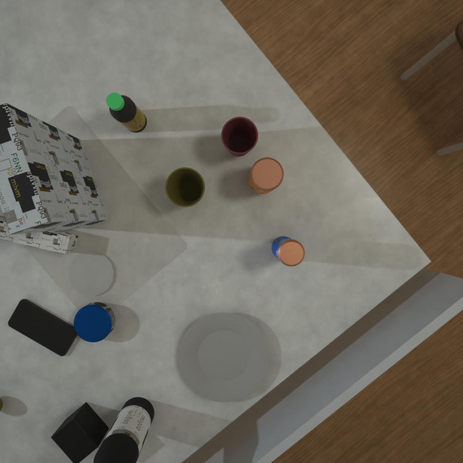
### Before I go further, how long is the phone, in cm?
15.1

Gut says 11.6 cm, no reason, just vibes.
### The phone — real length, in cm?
15.1

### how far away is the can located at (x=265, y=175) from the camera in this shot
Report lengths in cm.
76.1

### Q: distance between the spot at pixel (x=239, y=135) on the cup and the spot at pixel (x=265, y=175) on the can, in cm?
16.3

